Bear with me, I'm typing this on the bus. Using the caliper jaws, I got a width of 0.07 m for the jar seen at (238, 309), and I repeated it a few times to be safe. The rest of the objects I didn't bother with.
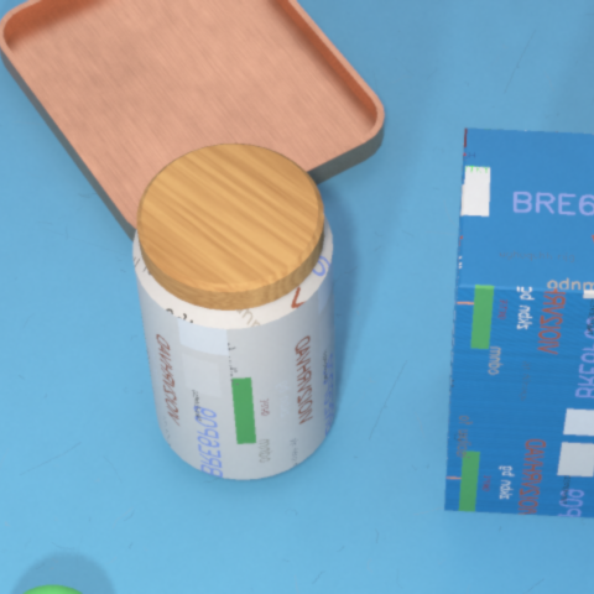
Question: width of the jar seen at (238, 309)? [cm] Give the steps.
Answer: Actual size: about 7.0 cm, as given
There's nothing to calculate: the width is 7.0 cm.
